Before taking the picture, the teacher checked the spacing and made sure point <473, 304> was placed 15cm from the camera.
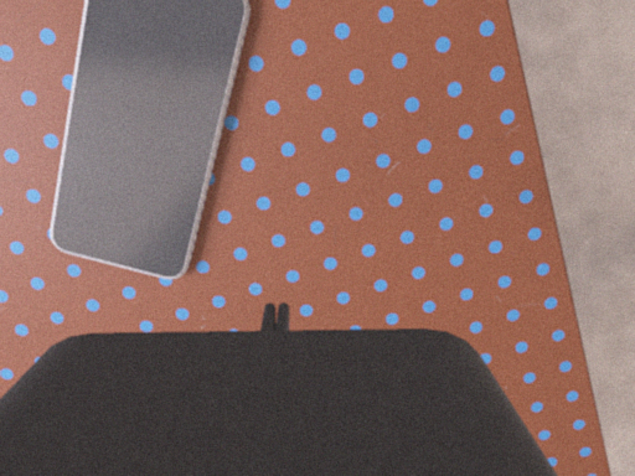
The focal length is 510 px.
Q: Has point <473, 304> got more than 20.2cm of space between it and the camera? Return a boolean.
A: false
